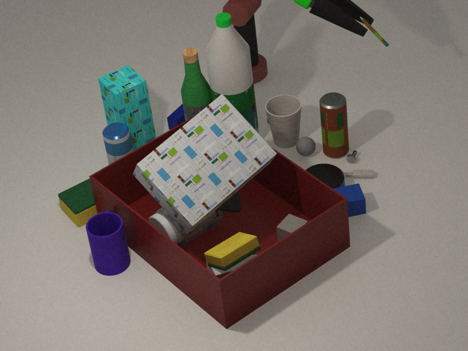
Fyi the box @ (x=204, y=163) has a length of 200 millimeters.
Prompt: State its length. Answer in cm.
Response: 20

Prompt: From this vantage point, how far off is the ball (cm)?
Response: 244

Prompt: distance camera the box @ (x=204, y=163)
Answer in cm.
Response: 220

